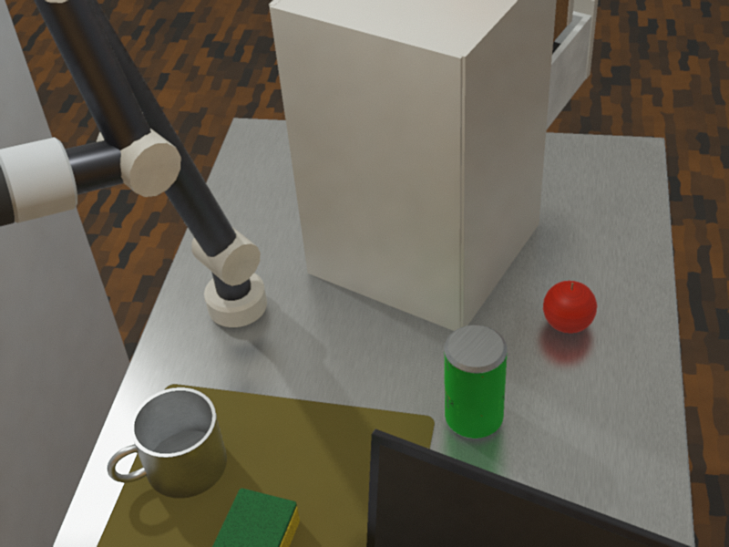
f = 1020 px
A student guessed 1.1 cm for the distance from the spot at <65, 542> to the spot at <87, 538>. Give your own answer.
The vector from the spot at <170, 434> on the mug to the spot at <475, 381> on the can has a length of 35.4 cm.
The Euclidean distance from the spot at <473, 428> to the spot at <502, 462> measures 4.8 cm.
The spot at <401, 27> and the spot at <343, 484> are 48.3 cm apart.
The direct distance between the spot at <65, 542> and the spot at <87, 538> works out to 2.4 cm.
